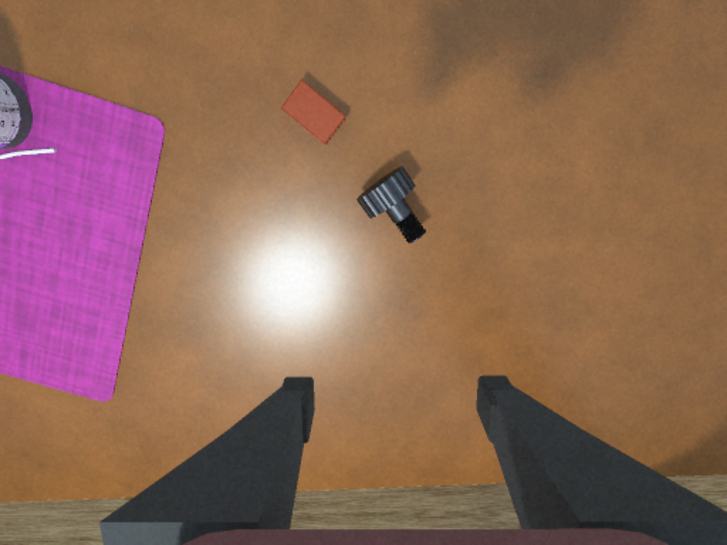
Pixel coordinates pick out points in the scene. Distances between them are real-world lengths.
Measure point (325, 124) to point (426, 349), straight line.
235 millimeters
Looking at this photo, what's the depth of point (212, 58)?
392 millimeters
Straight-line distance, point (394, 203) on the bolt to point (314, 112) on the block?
101 millimeters
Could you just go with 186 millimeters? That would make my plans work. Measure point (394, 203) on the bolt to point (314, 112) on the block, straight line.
101 millimeters
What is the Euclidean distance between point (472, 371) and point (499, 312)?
67 millimeters
